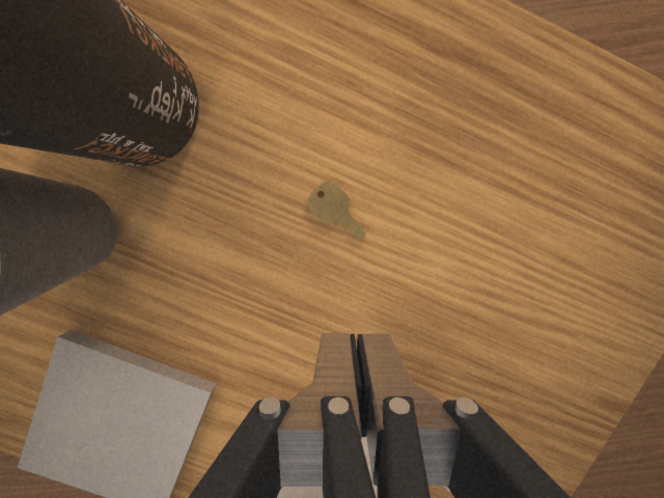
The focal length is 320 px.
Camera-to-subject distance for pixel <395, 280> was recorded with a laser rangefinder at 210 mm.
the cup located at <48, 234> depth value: 143 mm
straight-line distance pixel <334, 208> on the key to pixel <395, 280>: 63 mm
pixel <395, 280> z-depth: 210 mm
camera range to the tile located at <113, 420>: 212 mm
